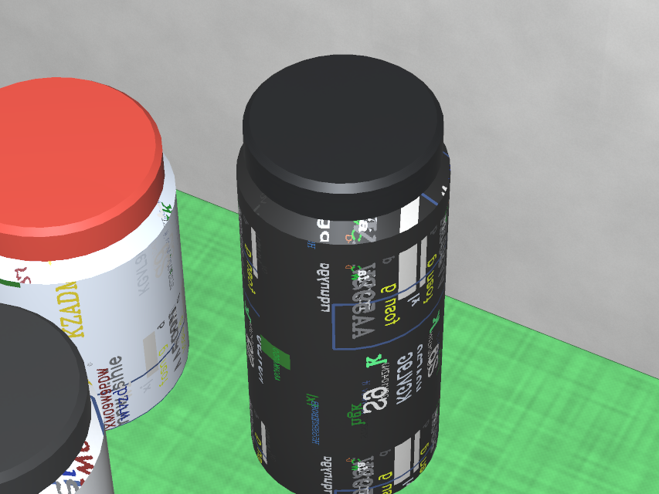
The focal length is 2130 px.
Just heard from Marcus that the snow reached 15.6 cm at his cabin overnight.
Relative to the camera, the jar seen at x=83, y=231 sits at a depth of 64.8 cm.
